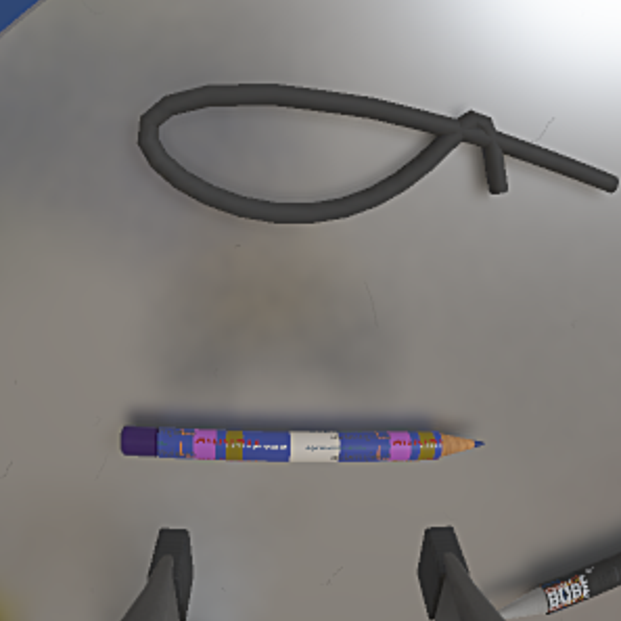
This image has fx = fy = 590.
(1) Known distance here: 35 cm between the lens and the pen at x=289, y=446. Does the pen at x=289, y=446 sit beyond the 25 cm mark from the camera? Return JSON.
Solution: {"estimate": true}
